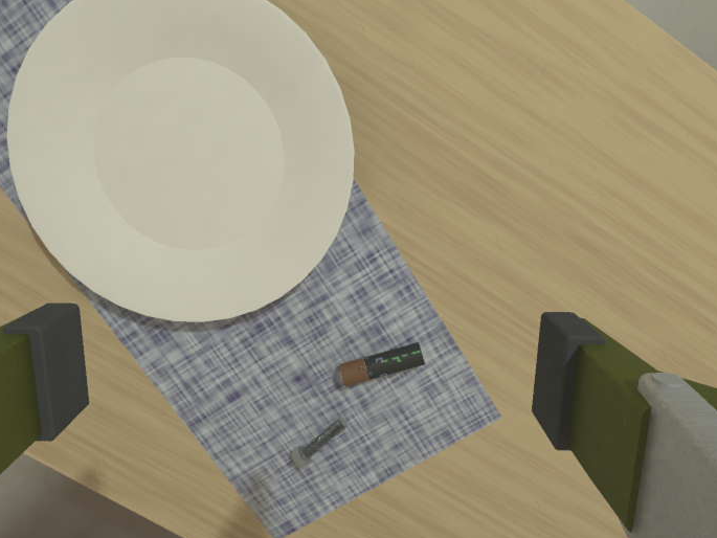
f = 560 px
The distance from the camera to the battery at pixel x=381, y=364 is 0.428 m.
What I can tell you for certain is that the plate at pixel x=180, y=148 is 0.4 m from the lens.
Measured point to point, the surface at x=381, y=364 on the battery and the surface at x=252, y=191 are 0.164 m apart.
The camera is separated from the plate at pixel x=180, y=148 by 0.4 m.
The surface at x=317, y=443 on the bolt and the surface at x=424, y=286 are 0.154 m apart.
